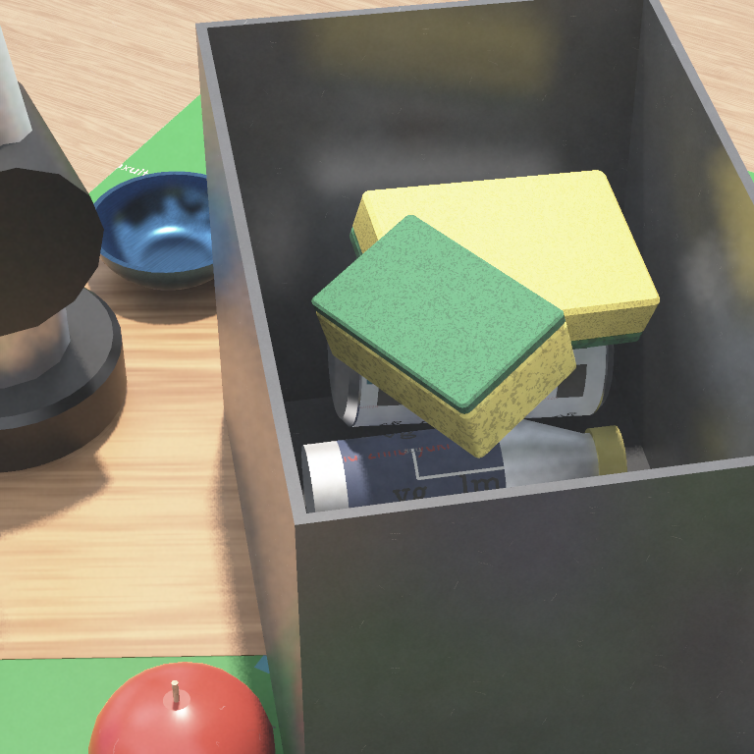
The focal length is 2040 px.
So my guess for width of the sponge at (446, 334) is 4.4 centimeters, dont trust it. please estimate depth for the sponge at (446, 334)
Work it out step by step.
Actual size ~ 6.4 cm
Endpoints: (396, 400), (492, 265)
Size in the image = sqrt((492 - 396)**2 + (400 - 265)**2) = 166 px
Depth = focal length * actual size / size in the image = 2040 * 6.4 / 166 = 78.7 cm
